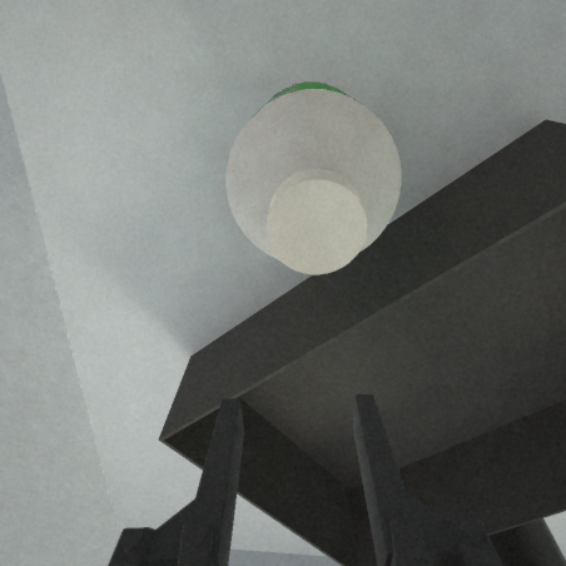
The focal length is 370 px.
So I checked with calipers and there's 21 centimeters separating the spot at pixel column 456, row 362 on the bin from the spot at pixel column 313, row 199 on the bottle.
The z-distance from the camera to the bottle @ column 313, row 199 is 8.3 centimeters.
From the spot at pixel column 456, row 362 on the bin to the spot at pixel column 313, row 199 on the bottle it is 21 centimeters.
